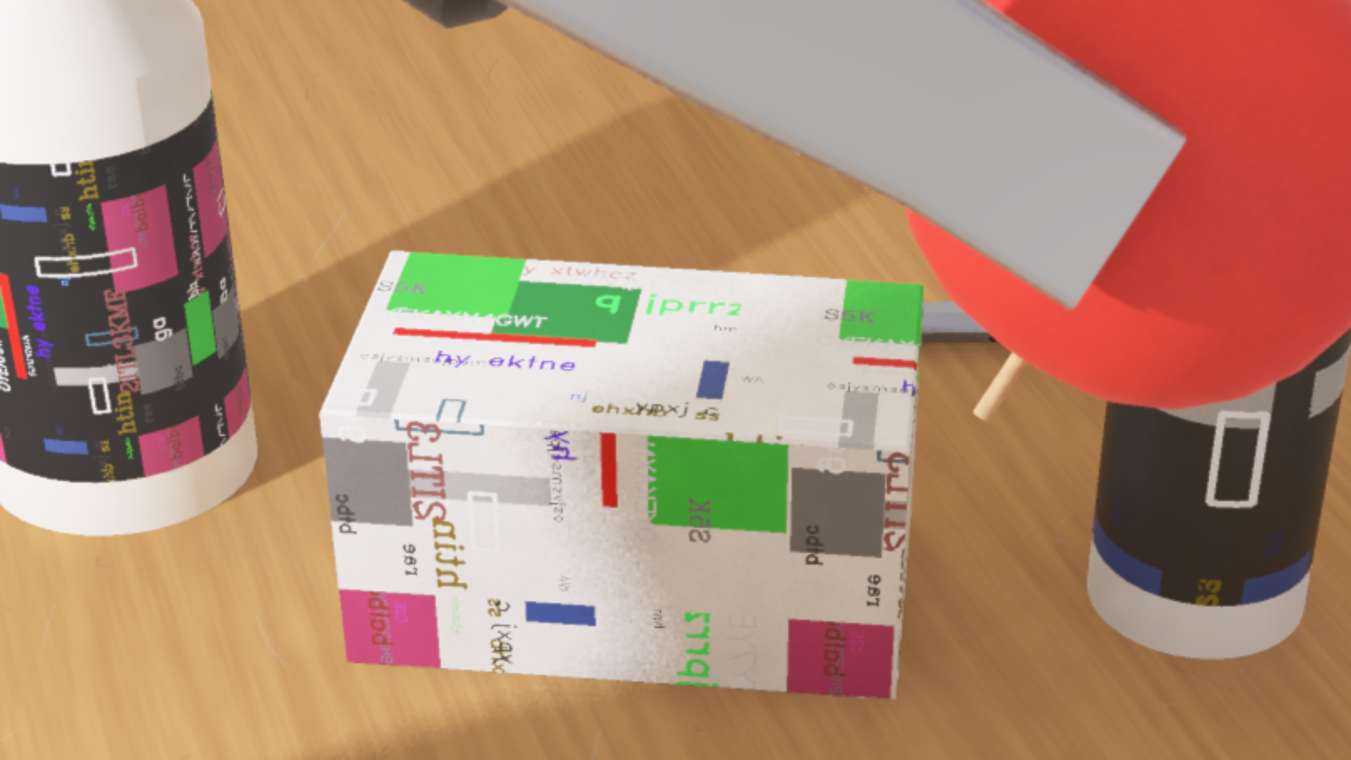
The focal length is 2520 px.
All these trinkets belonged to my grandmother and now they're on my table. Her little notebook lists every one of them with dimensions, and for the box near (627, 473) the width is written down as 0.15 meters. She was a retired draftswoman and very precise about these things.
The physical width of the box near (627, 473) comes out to 0.15 meters.
